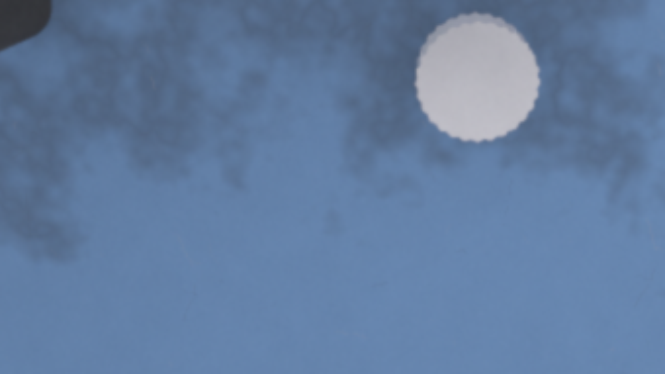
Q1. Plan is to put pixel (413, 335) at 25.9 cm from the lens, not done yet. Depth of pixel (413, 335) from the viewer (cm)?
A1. 33

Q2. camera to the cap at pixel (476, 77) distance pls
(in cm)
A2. 26.5

